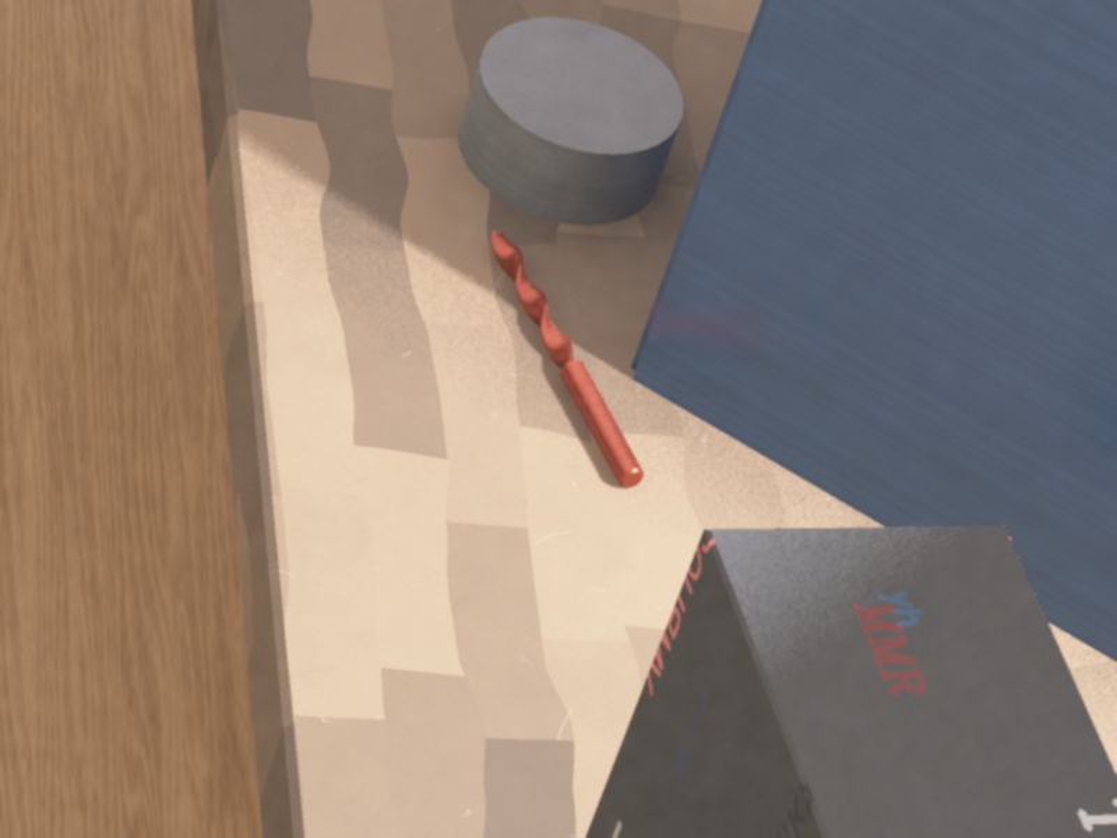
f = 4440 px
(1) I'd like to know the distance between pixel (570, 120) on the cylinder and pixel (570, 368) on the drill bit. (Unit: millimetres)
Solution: 77 millimetres
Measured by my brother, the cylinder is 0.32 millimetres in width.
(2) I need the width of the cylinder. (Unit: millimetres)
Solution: Roughly 54 millimetres. The 0.32 millimetres figure must have the wrong number or unit.
